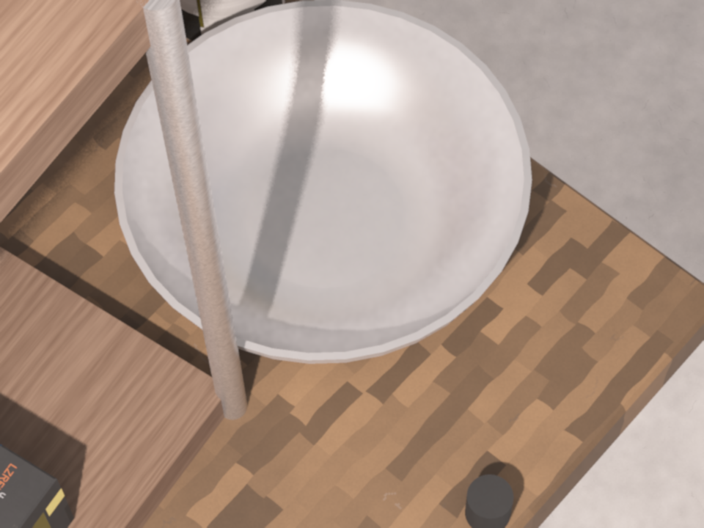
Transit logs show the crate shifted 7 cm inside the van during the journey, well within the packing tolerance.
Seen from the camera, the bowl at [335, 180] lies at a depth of 74.8 cm.
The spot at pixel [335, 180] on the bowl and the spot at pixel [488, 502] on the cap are 15.6 cm apart.
